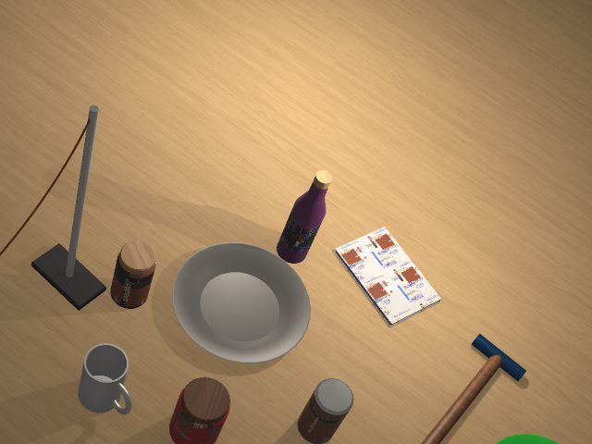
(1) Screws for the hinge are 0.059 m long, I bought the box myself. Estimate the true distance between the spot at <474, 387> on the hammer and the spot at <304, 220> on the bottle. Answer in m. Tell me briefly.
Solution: Roughly 0.43 m.
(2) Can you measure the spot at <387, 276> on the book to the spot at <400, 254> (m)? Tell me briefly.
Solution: The distance is about 0.06 m.
